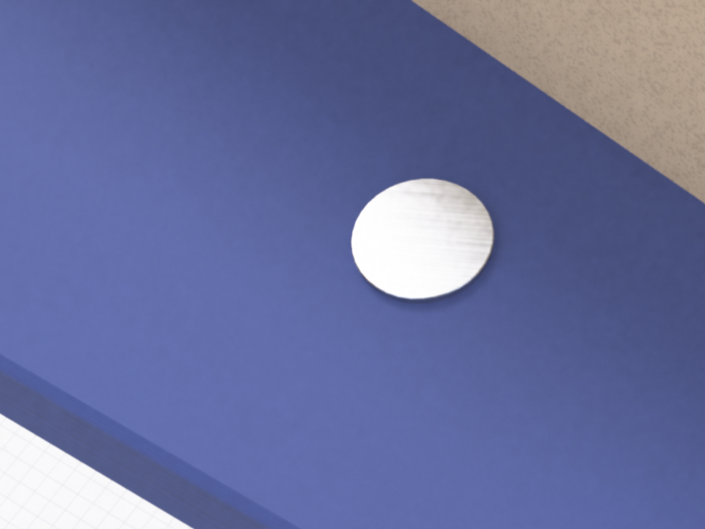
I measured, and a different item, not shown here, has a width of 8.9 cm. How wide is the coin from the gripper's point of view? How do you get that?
Distance ≈ 36.1 cm
Opposite edges: (351, 241), (493, 241)
Apparent size = 493 - 351 = 142 px
Focal length ≈ 2010 px
True size = distance × apparent size / focal length = 36.1 × 142 / 2010 = 2.6 cm
